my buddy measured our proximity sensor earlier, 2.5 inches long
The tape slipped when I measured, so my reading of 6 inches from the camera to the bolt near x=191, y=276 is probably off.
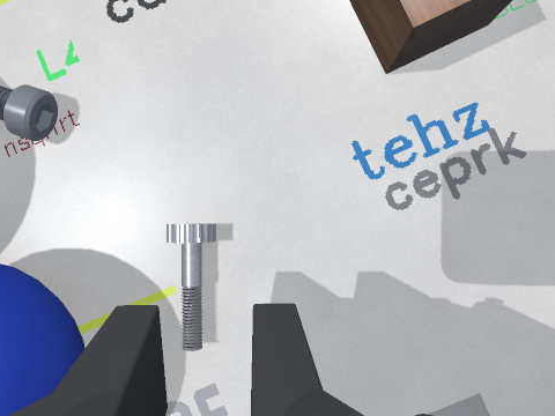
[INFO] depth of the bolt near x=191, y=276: 5 inches
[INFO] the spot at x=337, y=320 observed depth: 5 inches
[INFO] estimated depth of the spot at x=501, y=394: 5 inches
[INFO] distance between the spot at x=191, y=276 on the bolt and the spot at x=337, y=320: 2 inches
